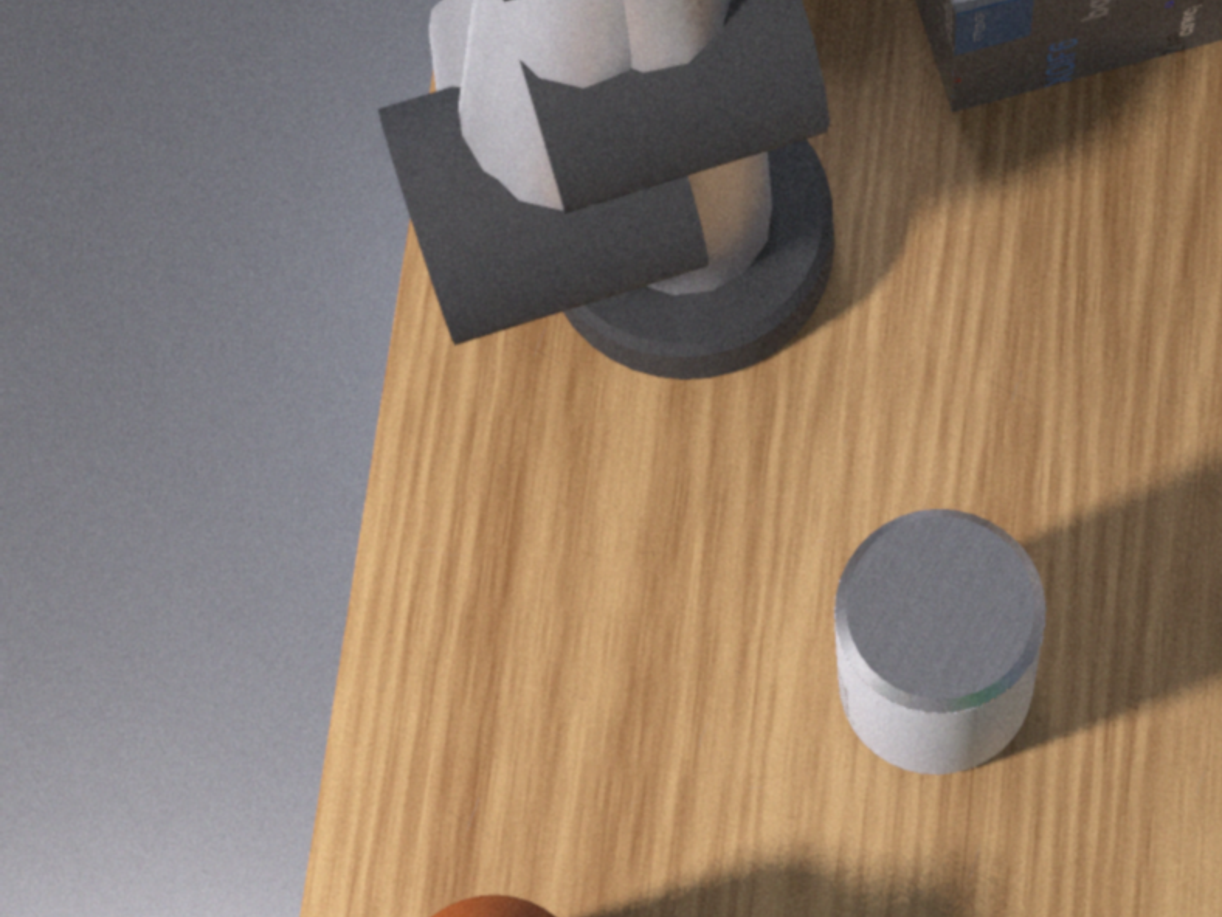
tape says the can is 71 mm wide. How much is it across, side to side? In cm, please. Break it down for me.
Physical span = 7.1 cm (from the question)
Answer: 7.1 cm
